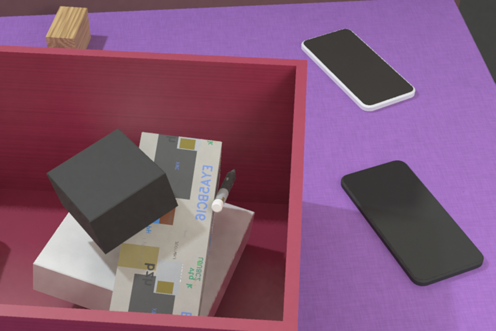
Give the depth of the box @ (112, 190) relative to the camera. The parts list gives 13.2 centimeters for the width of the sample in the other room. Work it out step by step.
Actual size ~ 7.9 cm
Edges: (72, 216), (153, 162)
Size in the image = sqrt((153 - 72)**2 + (216 - 162)**2) = 97 px
Focal length ~ 930 px
Distance from the camera = focal length * actual size / size in the image = 930 * 7.9 / 97 = 75.7 cm
